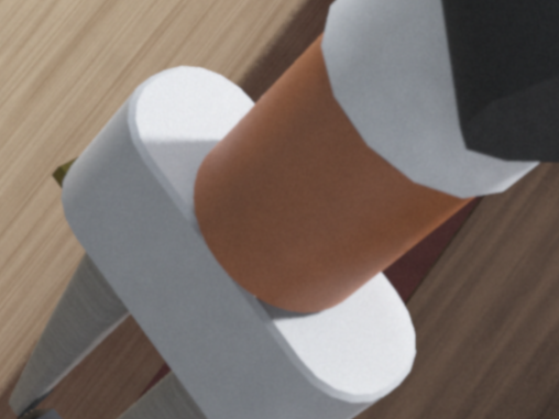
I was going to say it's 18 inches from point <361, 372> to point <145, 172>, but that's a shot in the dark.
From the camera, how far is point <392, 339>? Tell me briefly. The z-distance from the camera to point <392, 339> is 17.1 inches.
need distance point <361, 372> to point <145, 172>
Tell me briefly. The direct distance between point <361, 372> and point <145, 172> works out to 3.2 inches.
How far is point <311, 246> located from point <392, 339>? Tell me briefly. From point <311, 246> to point <392, 339> it is 2.2 inches.
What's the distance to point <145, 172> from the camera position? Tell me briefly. In camera coordinates, point <145, 172> has a depth of 16.6 inches.
